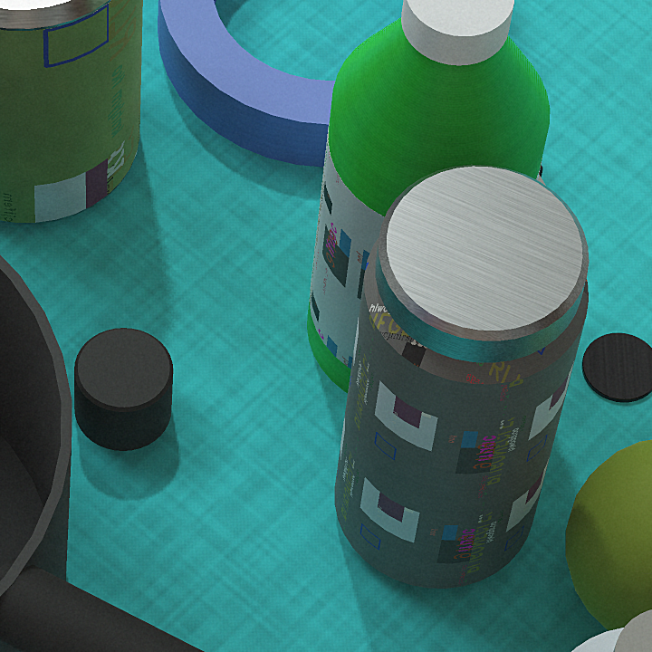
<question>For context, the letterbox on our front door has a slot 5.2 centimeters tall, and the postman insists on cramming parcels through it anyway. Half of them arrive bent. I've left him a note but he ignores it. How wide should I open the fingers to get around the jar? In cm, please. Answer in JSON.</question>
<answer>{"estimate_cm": 6}</answer>
